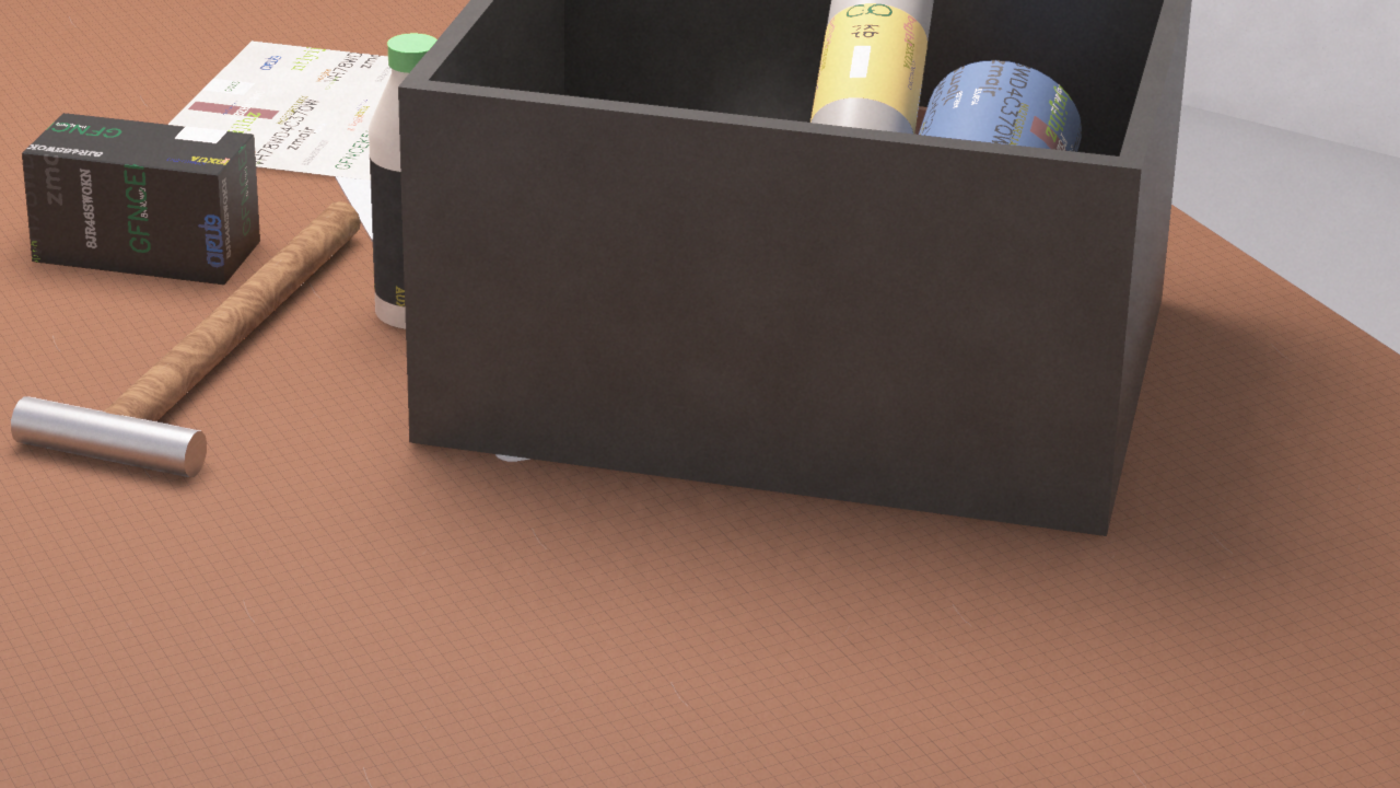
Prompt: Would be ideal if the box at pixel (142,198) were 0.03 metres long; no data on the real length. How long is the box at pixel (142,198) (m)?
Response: 0.15 metres.

